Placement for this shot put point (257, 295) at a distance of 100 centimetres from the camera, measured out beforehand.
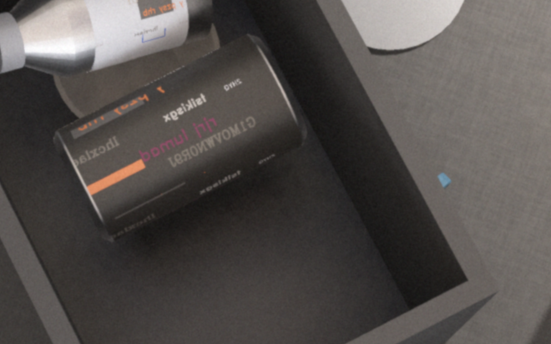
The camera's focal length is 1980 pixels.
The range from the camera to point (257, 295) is 100 centimetres.
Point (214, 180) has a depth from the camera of 89.4 centimetres.
